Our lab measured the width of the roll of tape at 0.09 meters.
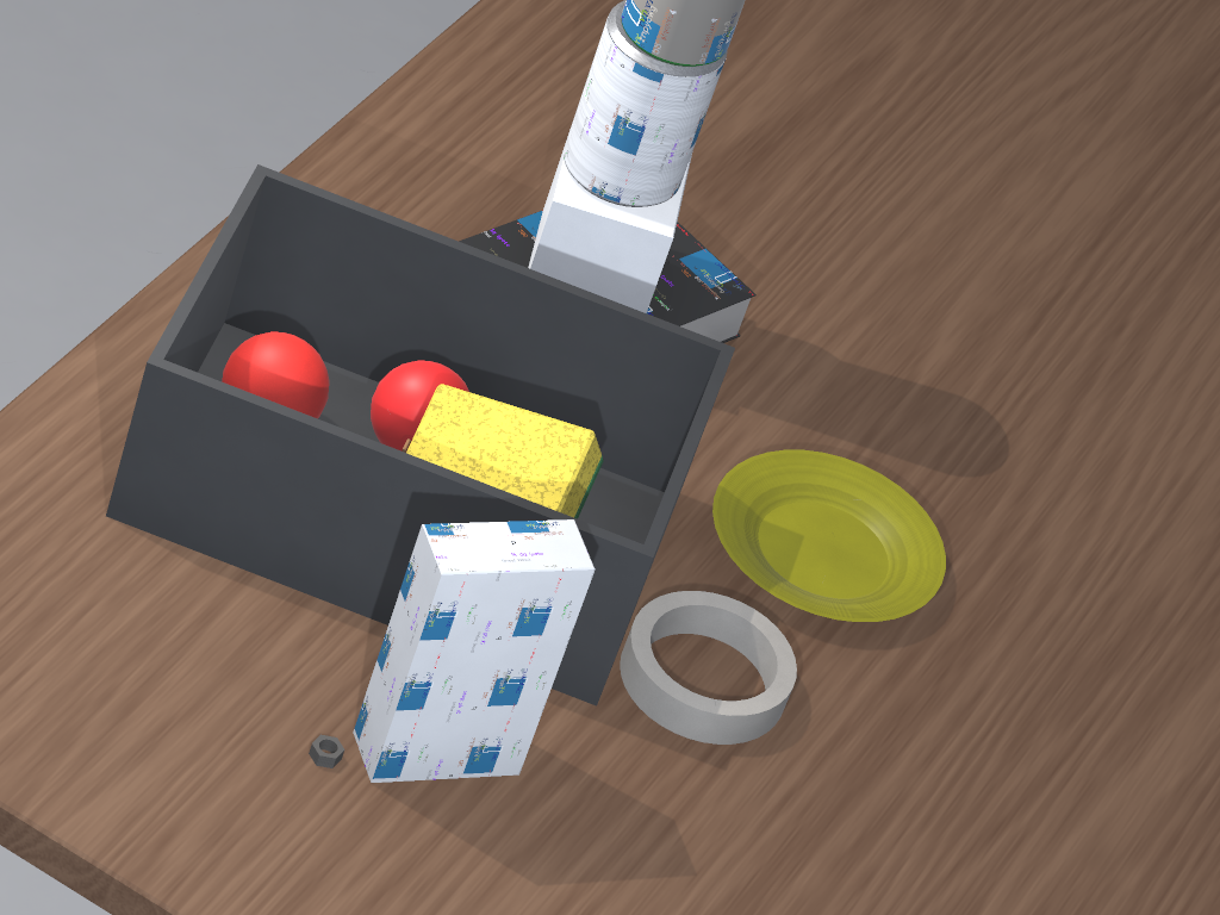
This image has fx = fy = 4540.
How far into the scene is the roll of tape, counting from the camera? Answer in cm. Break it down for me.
Actual size = 9.0 cm, as given
Endpoints: (628, 635), (786, 698)
Size in pixels = sqrt((786 - 628)**2 + (698 - 635)**2) = 170 px
Depth = focal length * actual size / size in pixels = 4540 * 9.0 / 170 = 240.4 cm
